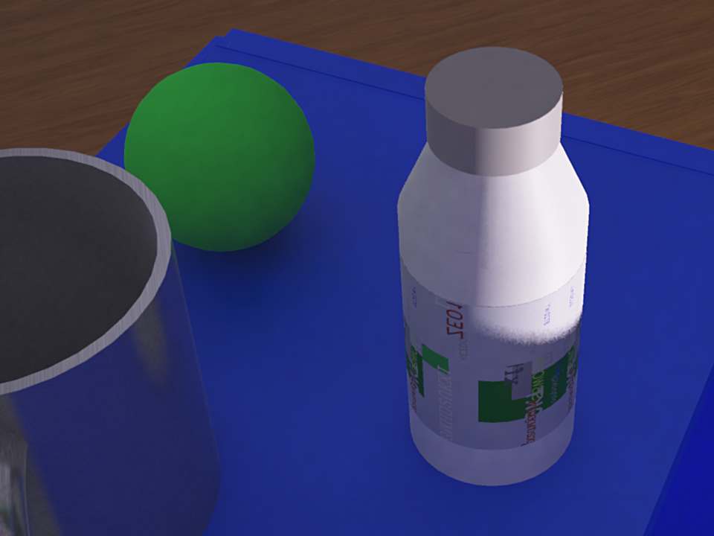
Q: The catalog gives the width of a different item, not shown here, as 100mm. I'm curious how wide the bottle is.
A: 43mm
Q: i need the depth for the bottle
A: 300mm
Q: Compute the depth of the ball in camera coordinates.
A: 381mm
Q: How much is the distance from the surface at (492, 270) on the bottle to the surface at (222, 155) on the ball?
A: 115mm
